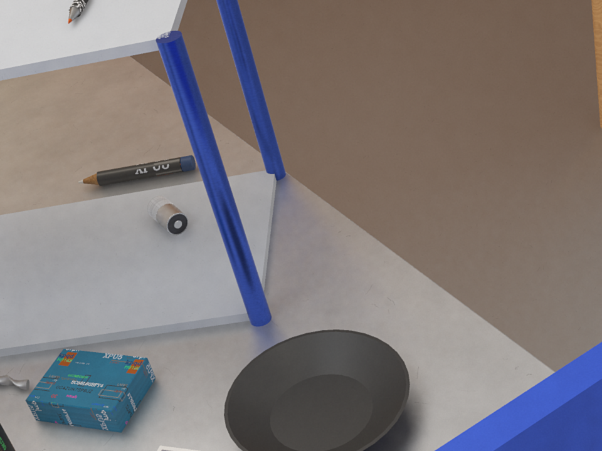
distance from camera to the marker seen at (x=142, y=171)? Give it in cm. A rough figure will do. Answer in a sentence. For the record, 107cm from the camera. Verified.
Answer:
Relative to the camera, the marker seen at (x=142, y=171) sits at a depth of 107cm.
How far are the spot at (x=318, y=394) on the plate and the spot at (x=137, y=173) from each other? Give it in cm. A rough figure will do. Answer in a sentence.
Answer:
From the spot at (x=318, y=394) on the plate to the spot at (x=137, y=173) it is 40cm.
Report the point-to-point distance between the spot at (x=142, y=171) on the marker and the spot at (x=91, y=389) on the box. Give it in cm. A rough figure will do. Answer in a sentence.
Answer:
The Euclidean distance from the spot at (x=142, y=171) on the marker to the spot at (x=91, y=389) on the box measures 33cm.
